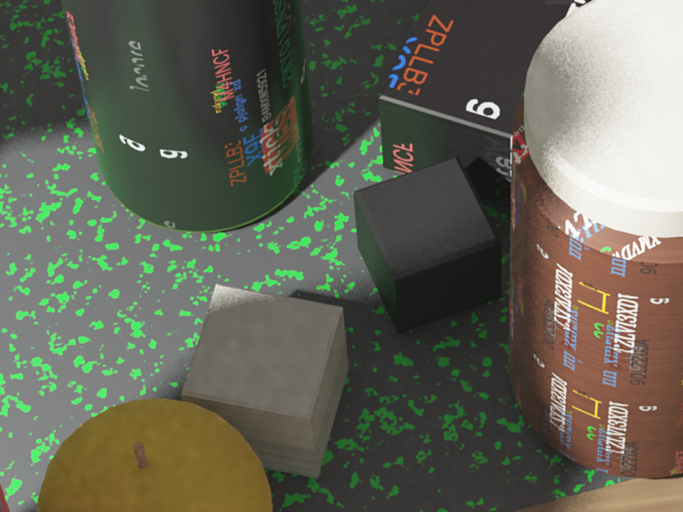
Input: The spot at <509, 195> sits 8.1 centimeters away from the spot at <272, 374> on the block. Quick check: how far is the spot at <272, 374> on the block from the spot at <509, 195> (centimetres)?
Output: 8.1 cm
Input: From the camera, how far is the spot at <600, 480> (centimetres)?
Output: 53.9 cm
